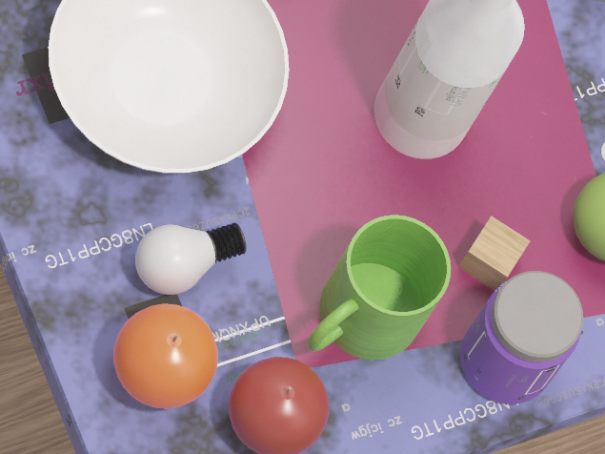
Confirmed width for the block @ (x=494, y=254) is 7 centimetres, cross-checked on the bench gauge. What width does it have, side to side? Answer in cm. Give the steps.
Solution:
Physical size = 7.0 cm (from the question)
There's nothing to calculate: the width is 7.0 cm.
